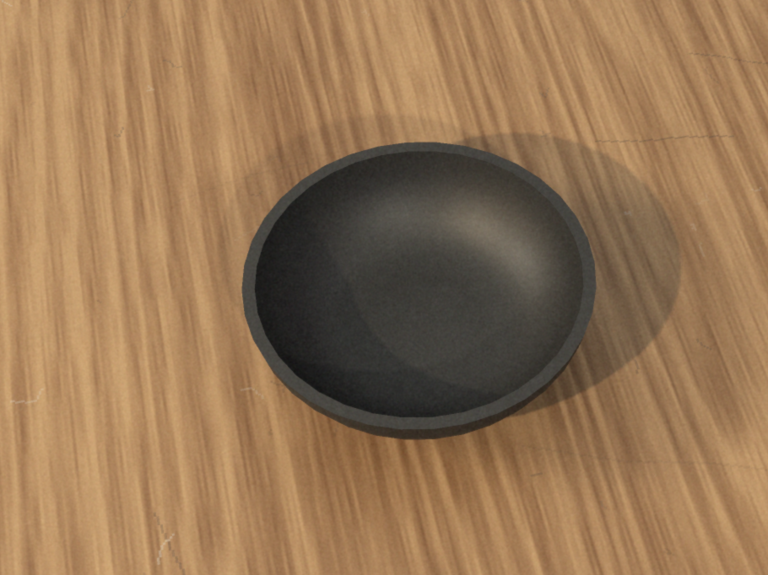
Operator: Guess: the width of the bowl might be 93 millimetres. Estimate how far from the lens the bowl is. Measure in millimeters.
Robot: 365 mm
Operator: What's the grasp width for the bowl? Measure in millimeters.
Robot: 82 mm
